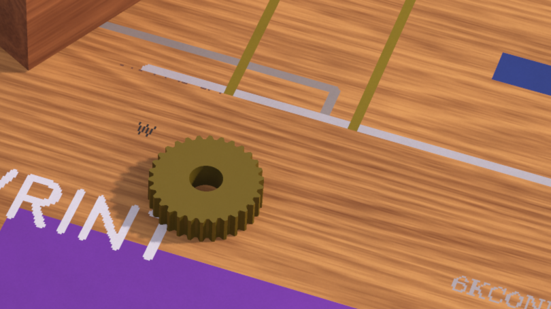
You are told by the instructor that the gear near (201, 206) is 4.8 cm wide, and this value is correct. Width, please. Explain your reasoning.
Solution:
Real size ≈ 4.8 cm (from the question)
So the width is 4.8 cm.
